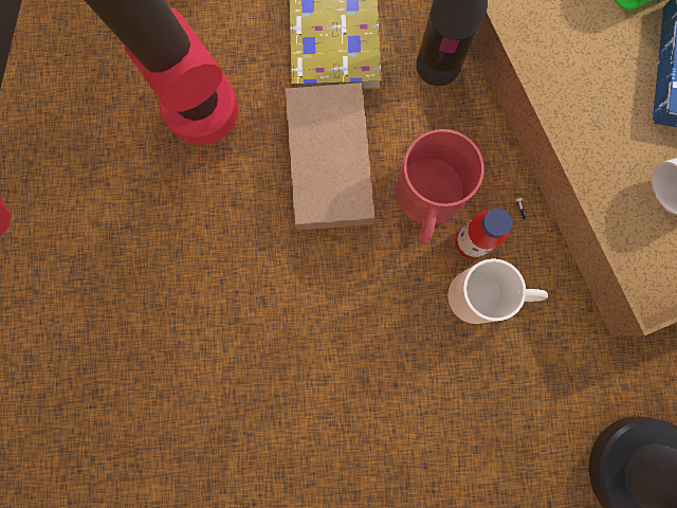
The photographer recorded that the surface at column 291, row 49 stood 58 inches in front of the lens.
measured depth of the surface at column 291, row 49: 58 inches
